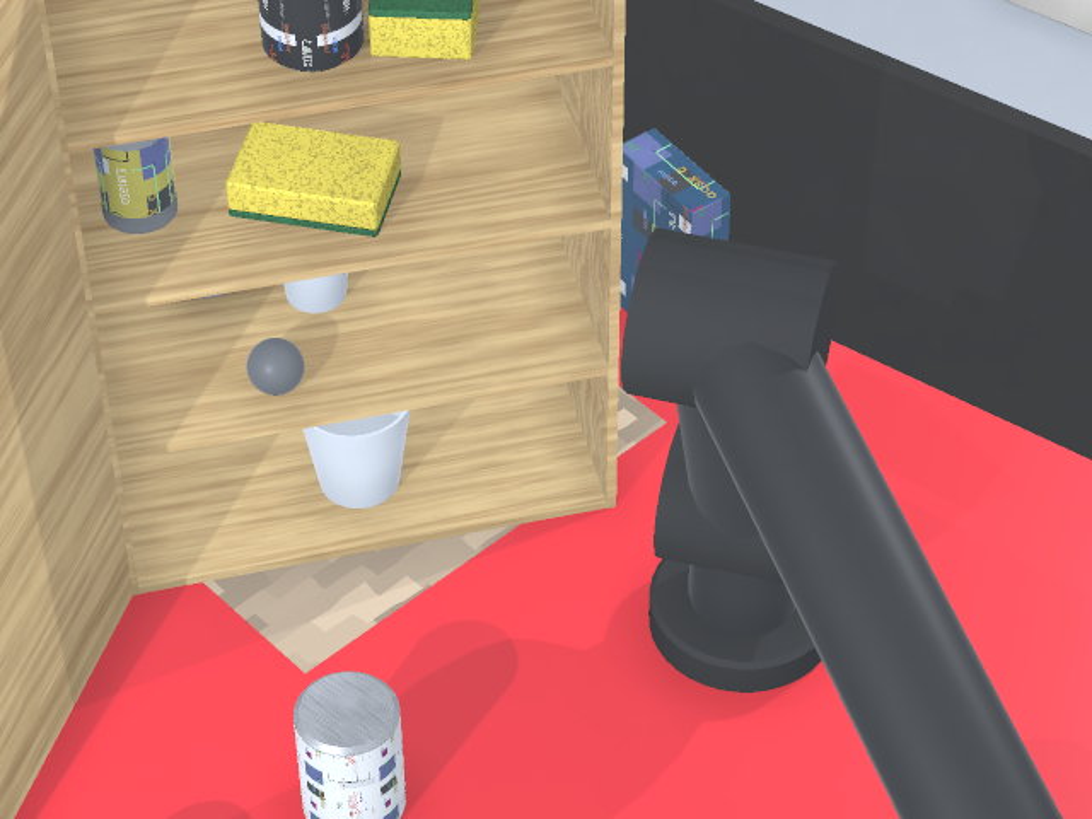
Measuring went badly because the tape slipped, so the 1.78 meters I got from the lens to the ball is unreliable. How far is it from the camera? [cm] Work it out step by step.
Actual size: about 4.1 cm
Opposite edges: (255, 346), (295, 386)
Apparent size = sqrt((295 - 255)^2 + (386 - 346)^2) = 57 px
Focal length: about 2940 px
Distance from the camera = focal length * actual size / apparent size = 2940 * 4.1 / 57 = 211.5 cm
